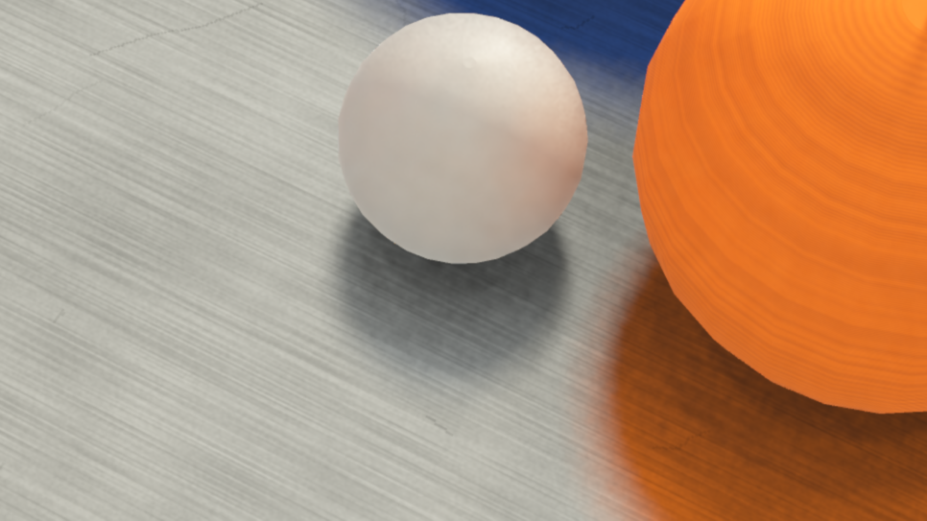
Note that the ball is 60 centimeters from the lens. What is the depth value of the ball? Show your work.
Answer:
Depth = 60.0 cm (as stated)
So the depth is 60.0 cm.
